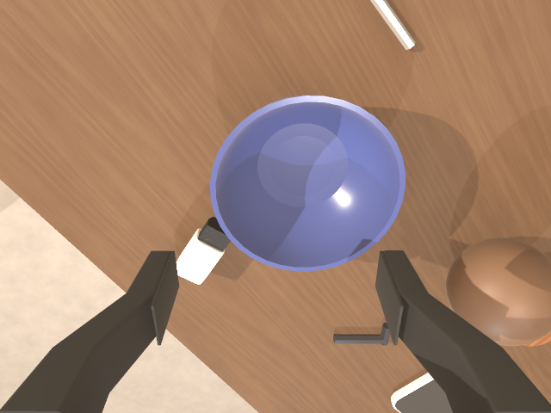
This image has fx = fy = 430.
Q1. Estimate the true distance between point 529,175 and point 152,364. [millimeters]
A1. Approx. 1342 mm

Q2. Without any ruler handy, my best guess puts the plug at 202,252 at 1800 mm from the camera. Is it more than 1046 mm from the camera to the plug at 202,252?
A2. No

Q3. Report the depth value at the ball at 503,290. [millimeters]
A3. Approx. 245 mm

